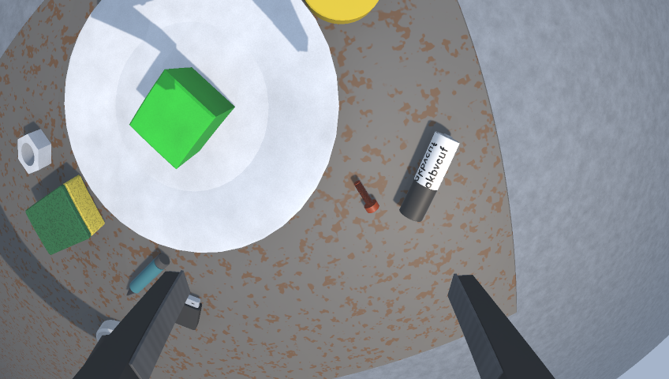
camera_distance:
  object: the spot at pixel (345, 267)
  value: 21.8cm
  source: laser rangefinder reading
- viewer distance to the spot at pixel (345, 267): 21.8cm
